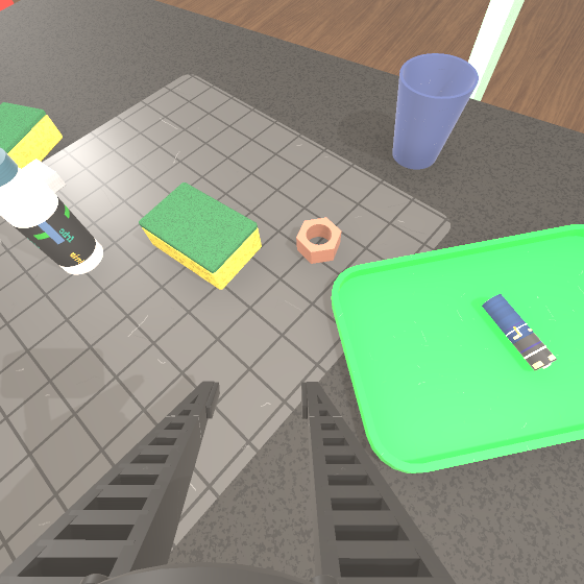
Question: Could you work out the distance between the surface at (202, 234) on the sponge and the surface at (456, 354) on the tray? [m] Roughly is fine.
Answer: Approximately 0.25 meters.

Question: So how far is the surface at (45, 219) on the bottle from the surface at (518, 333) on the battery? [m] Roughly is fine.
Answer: It's about 0.4 meters.

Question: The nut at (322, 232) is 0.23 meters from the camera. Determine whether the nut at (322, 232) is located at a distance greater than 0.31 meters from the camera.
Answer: nope

